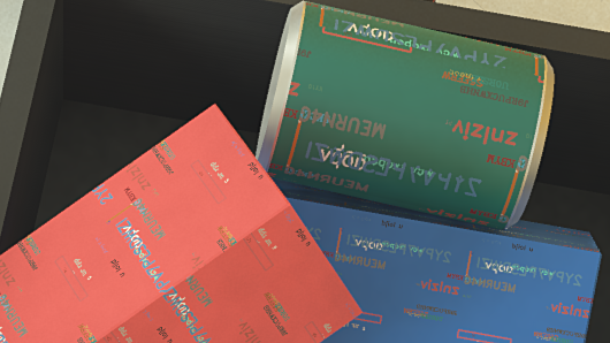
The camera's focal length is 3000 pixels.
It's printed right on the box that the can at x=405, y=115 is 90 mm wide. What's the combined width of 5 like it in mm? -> 450 mm
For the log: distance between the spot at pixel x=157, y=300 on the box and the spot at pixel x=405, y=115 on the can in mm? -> 177 mm
